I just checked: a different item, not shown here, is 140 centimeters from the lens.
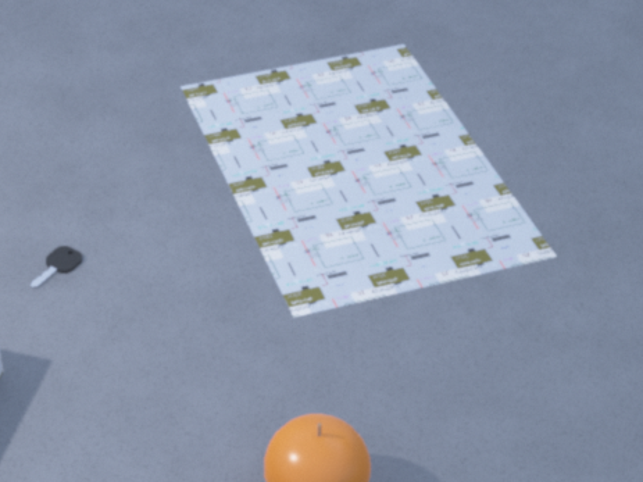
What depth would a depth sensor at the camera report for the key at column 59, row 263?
105.1 centimeters.
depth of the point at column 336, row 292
104.4 centimeters.
